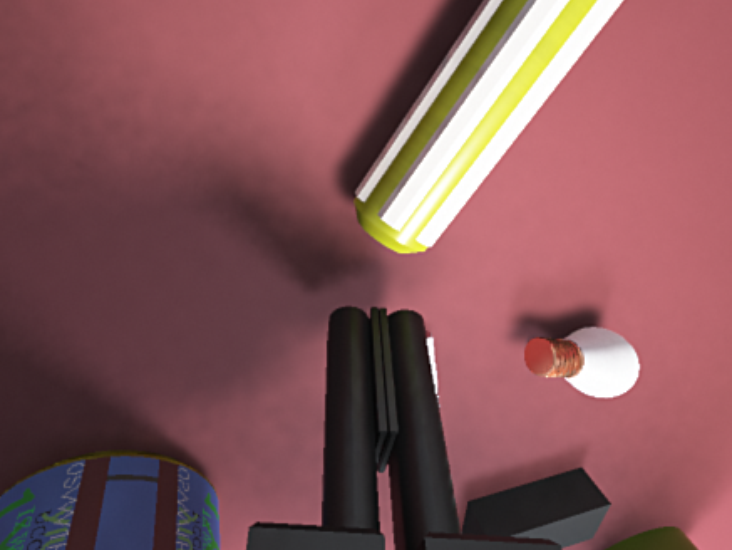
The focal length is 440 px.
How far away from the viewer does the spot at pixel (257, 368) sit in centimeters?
12.3
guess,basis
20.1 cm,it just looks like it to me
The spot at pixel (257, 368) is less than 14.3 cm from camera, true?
yes
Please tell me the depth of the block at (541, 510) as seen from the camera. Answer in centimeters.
20.7
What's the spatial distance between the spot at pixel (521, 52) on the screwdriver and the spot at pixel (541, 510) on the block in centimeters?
19.7
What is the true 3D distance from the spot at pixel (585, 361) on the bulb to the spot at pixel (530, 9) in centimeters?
10.5
